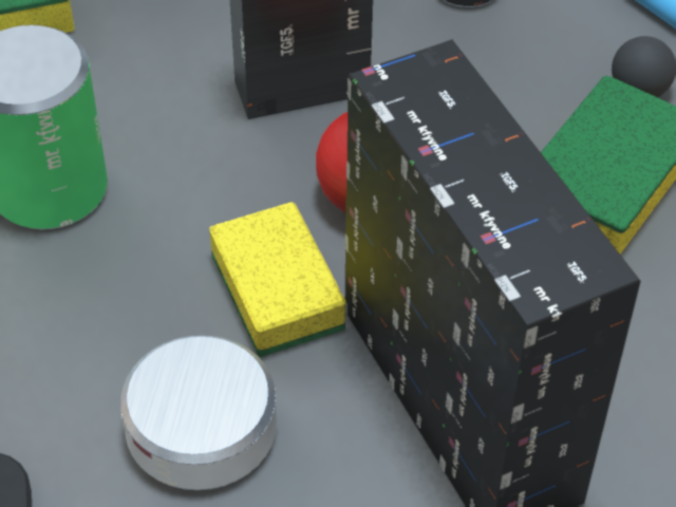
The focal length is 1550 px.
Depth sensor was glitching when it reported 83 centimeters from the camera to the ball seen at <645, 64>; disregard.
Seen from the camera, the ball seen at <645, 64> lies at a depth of 101.4 centimeters.
